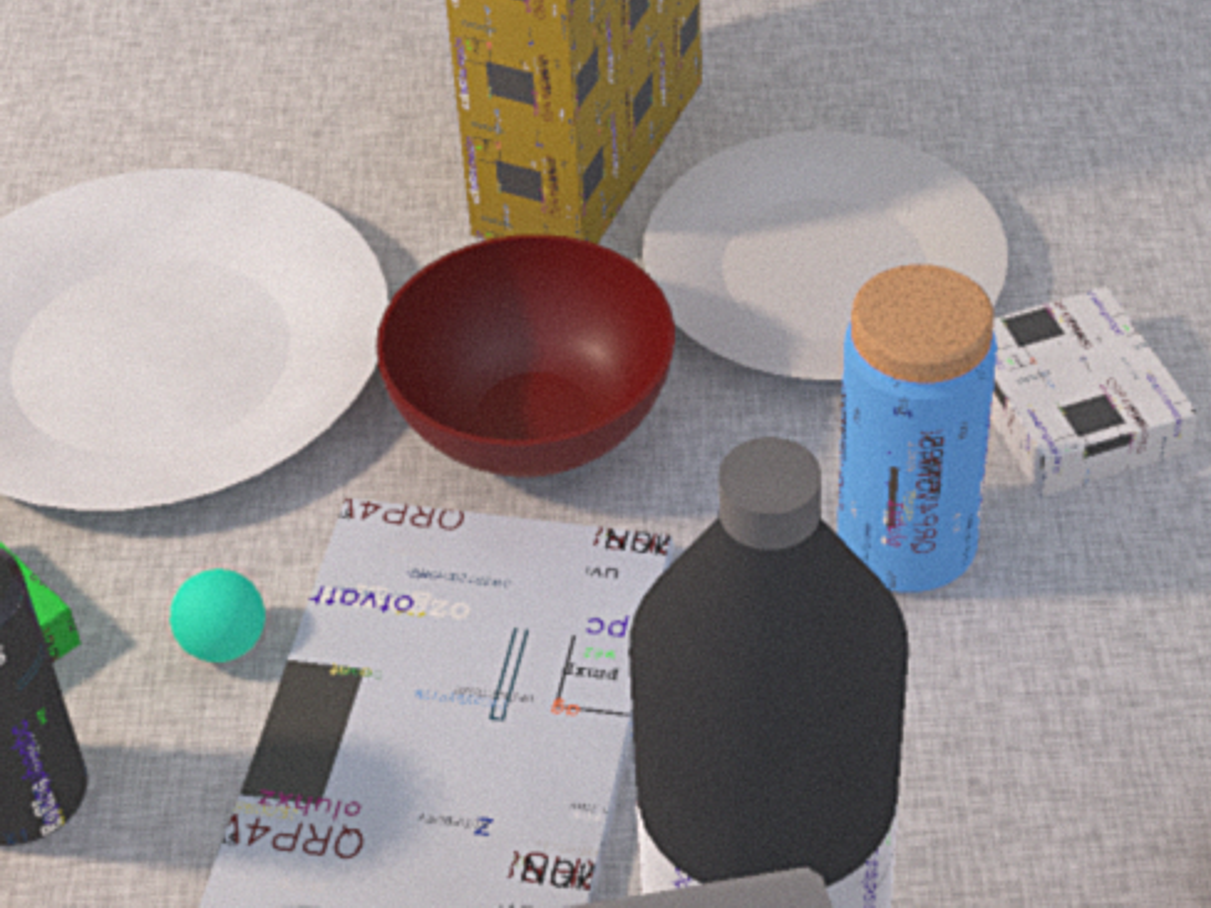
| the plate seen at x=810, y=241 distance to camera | 123.6 centimeters. |
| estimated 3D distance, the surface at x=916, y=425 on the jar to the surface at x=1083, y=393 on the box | 15.8 centimeters. |
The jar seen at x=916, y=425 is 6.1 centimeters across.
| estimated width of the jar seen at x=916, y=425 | 6.1 centimeters. |
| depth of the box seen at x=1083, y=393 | 113.5 centimeters. |
